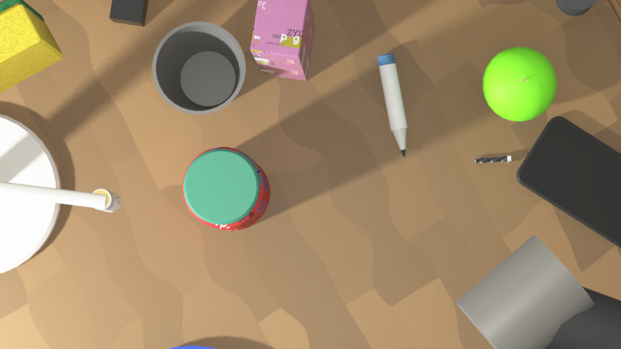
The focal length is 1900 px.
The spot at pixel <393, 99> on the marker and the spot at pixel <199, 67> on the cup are 17 centimetres apart.
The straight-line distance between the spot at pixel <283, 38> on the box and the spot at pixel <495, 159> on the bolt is 26 centimetres.
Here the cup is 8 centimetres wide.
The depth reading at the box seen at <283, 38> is 153 centimetres.
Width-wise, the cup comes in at 8 centimetres.
